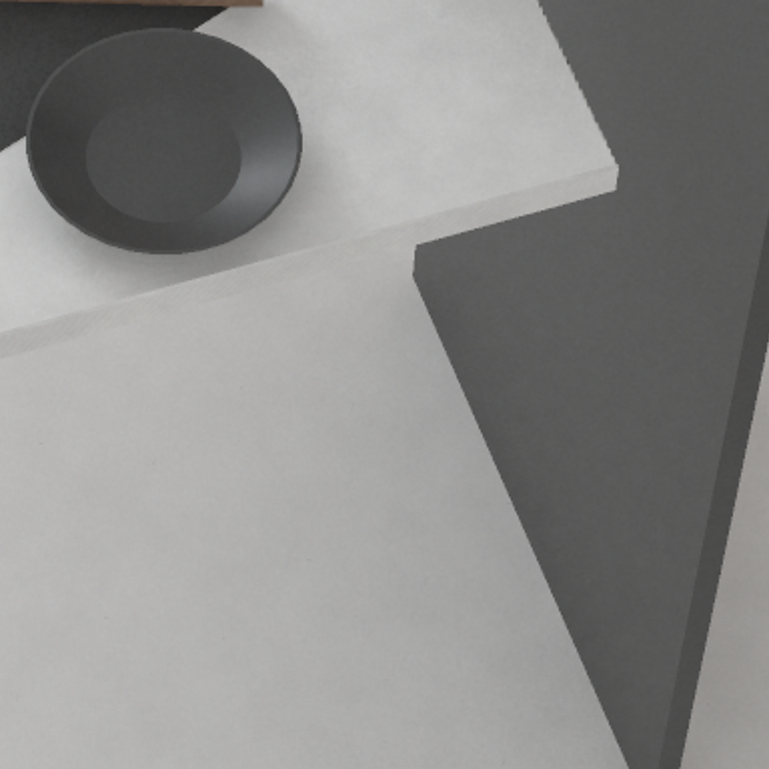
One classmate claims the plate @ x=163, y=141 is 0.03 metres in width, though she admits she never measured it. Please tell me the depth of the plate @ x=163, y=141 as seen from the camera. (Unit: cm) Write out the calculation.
Actual size ≈ 17.5 cm
Opposite edges: (27, 141), (301, 141)
Apparent size = 301 − 27 = 274 px
Focal length ≈ 4740 px
Distance from the camera = focal length × actual size / apparent size = 4740 × 17.5 / 274 = 302.7 cm
